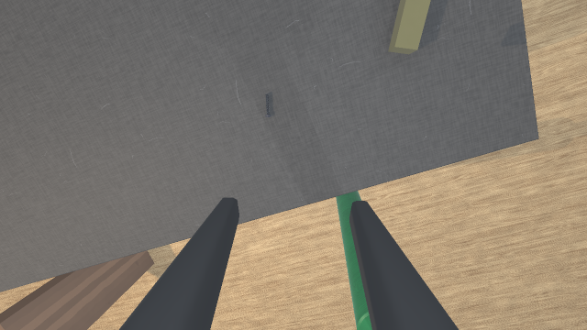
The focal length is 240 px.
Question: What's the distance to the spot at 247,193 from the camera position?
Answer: 14.7 inches

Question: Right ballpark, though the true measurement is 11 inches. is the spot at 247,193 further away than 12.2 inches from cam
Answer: No

